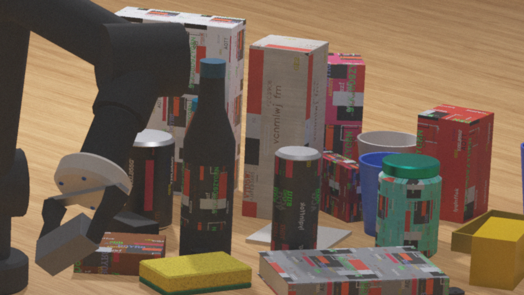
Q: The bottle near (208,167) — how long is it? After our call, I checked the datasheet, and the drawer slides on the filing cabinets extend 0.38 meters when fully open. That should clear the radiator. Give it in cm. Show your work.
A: Depth ≈ 318.6 cm
Edge pixels: (205, 247), (213, 58)
Apparent span = sqrt((213 - 205)^2 + (247 - 58)^2) = 189 px
Focal length ≈ 2800 px
Physical span = depth * apparent span / focal length = 318.6 * 189 / 2800 = 21.5 cm
